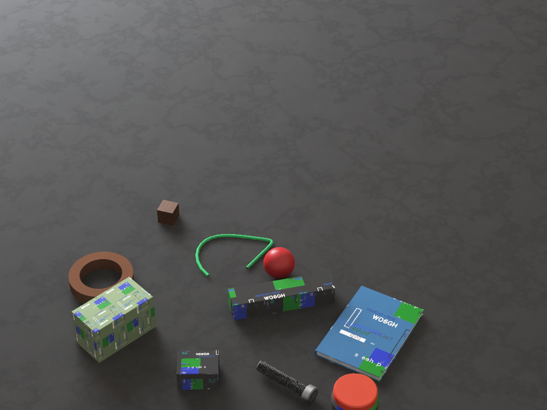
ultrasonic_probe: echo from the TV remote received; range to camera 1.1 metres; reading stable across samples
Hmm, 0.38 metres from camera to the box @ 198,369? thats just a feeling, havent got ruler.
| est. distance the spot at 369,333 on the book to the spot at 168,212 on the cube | 0.46 metres |
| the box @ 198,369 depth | 1.9 metres |
